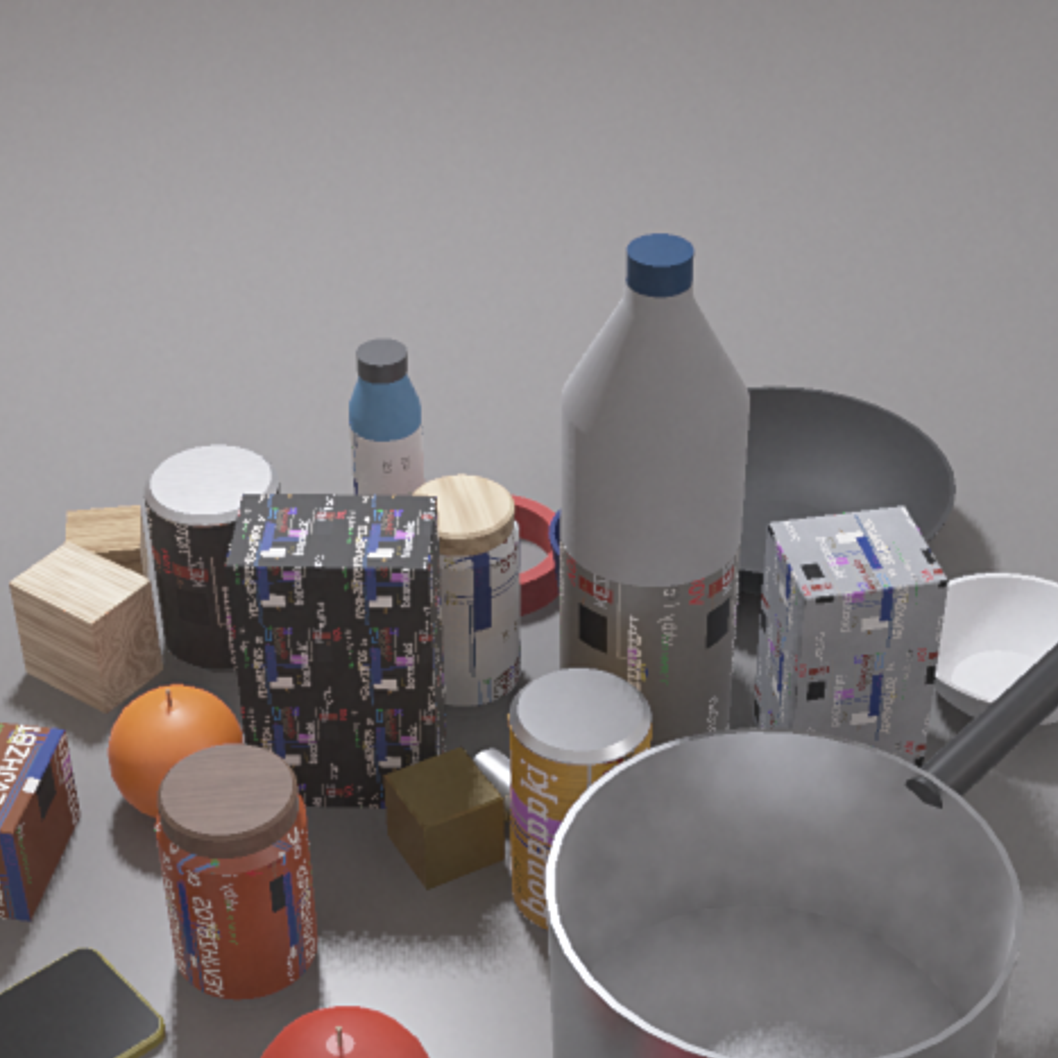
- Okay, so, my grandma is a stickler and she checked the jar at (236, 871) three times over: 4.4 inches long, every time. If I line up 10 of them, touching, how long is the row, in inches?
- 44 inches.
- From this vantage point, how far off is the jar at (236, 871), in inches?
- 35.1 inches.
